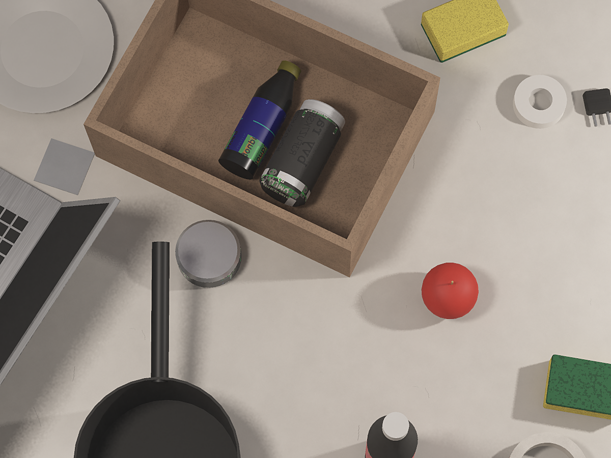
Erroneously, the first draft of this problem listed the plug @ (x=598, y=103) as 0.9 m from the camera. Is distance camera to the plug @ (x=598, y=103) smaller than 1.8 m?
no

